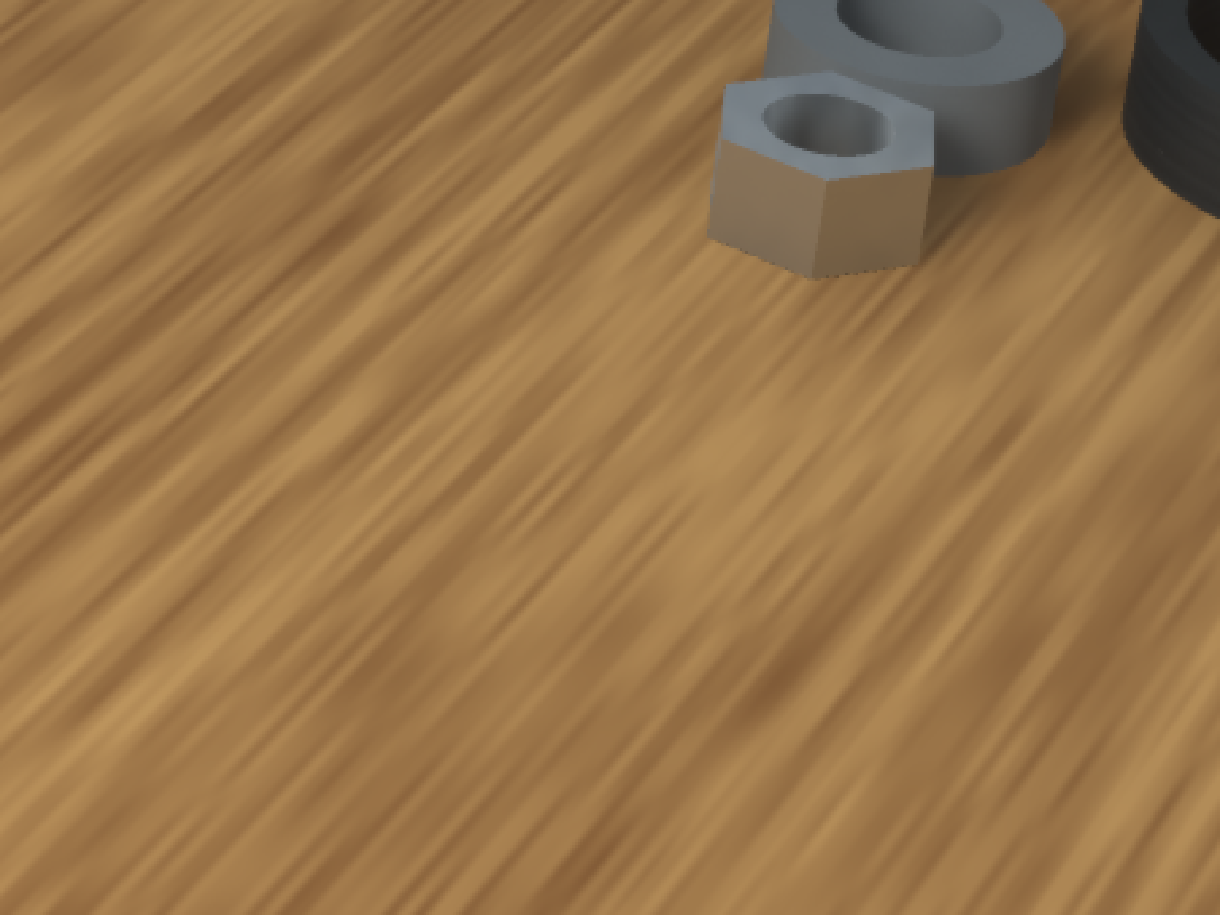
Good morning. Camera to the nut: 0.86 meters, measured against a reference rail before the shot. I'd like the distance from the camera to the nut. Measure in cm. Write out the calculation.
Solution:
Distance from the camera = 86.0 cm (your figure)
There's nothing to calculate: the depth is 86.0 cm.
